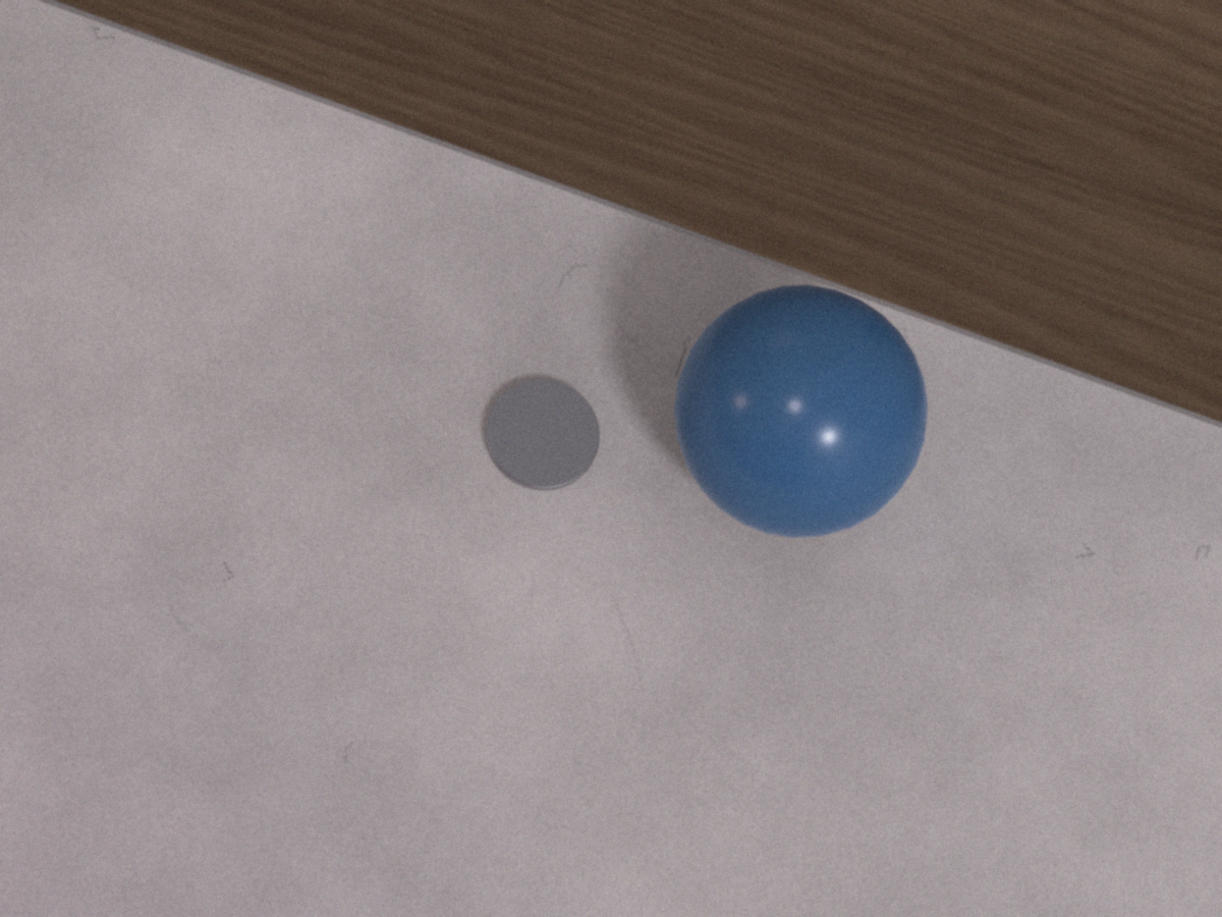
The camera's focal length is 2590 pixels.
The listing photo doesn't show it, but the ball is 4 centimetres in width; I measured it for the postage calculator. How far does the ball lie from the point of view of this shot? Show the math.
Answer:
True span = 4.0 cm, as given
Edges: (696, 341), (905, 481)
Apparent span = √((905 - 696)² + (481 - 341)²) = 252 px
Distance = focal length × true span / apparent span = 2590 × 4.0 / 252 = 41.1 cm
